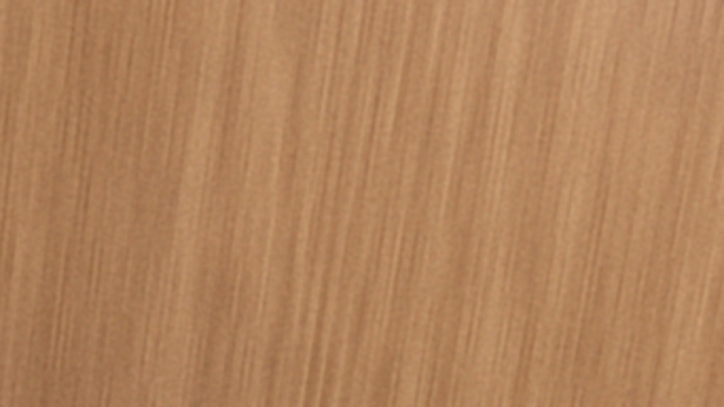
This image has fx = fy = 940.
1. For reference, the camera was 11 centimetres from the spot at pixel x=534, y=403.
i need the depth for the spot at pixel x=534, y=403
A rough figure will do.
The answer is 11 centimetres.
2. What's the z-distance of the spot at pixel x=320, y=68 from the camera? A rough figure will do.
11 centimetres from the camera.
